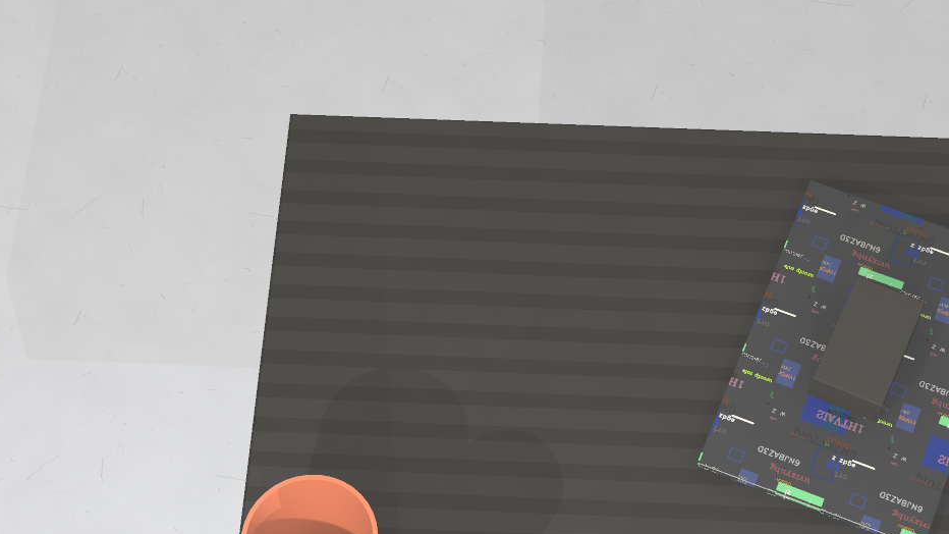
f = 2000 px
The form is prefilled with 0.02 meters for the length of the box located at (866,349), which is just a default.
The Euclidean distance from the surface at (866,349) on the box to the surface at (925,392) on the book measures 0.06 meters.
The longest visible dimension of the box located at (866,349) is 0.09 meters.
